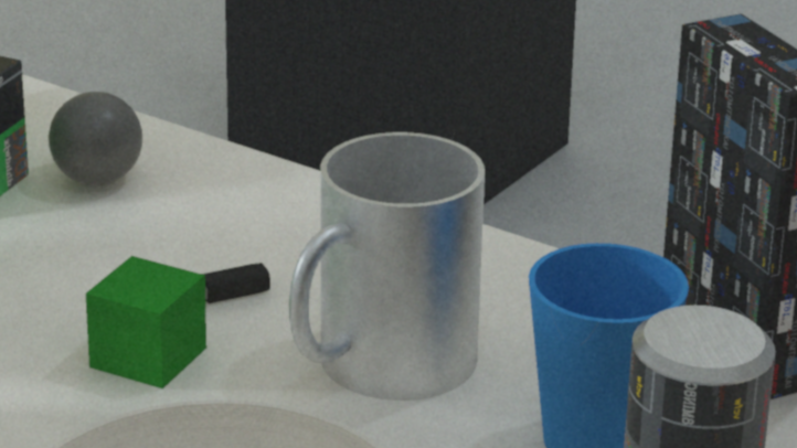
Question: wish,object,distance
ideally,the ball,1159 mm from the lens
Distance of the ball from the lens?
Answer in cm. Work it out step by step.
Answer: Physical size ≈ 5.5 cm
Edges: (49, 138), (141, 138)
Apparent size = 141 - 49 = 92 px
Focal length ≈ 2150 px
Depth = focal length × physical size / apparent size = 2150 × 5.5 / 92 = 128.5 cm
